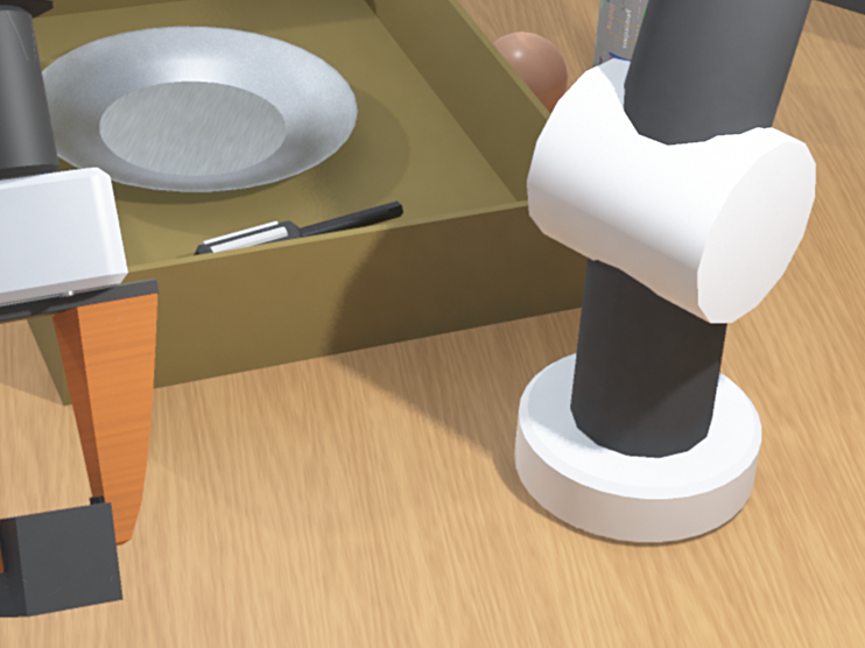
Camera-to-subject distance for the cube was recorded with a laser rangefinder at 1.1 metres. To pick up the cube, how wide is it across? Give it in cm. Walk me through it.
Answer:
Depth = 110.0 cm (your figure)
Edges: (8, 567), (117, 553)
Apparent size = √((117 − 8)² + (567 − 553)²) = 110 px
Focal length ≈ 2370 px
Real size = depth × apparent size / focal length = 110.0 × 110 / 2370 = 5.1 cm
